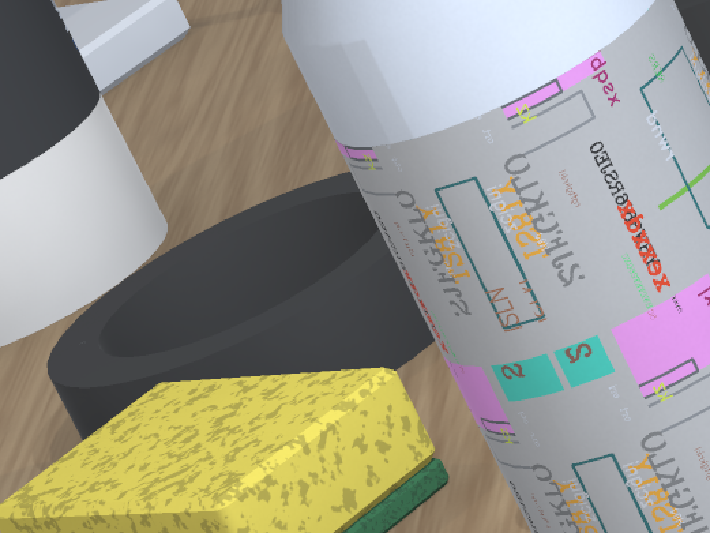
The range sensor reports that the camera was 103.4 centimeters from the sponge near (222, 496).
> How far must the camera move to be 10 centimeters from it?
93.4 centimeters.
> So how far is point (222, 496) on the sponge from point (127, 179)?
26.4 centimeters.
